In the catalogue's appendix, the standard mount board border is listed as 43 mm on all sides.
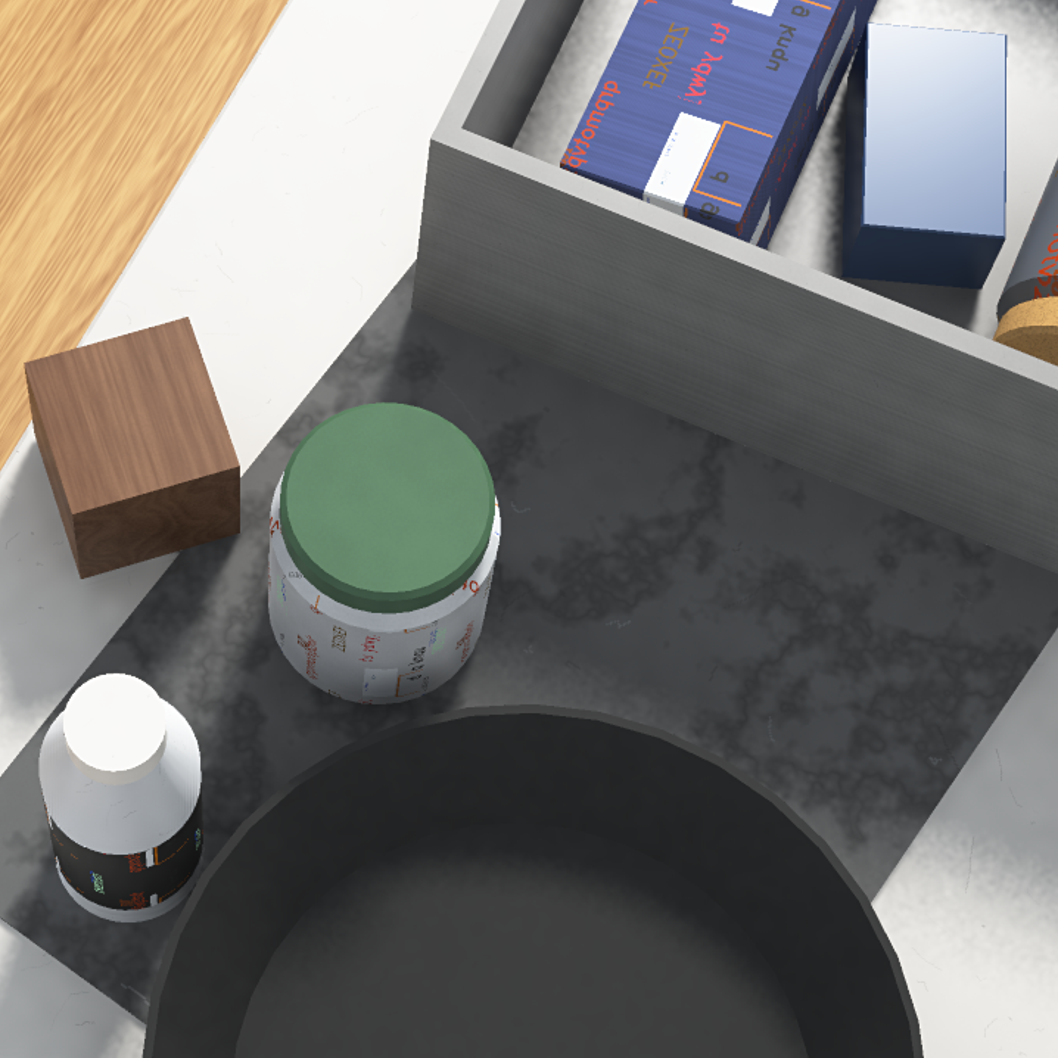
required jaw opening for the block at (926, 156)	54 mm
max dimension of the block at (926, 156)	90 mm
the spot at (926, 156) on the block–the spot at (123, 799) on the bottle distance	377 mm
